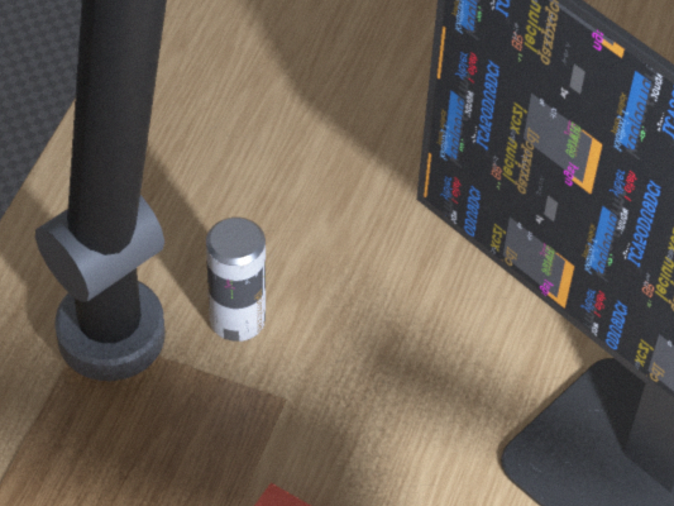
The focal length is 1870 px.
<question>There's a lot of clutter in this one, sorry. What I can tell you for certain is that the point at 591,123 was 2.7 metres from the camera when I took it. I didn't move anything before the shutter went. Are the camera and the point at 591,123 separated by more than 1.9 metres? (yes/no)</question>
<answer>Yes.</answer>
